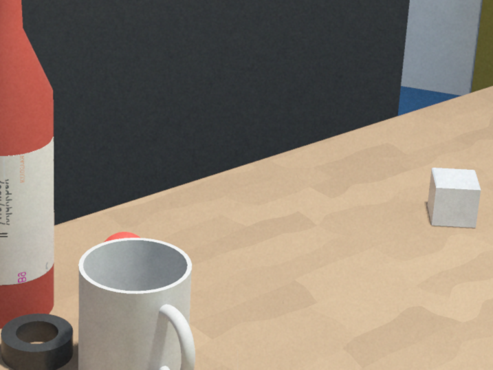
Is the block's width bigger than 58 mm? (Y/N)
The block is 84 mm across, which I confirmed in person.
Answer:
Y.
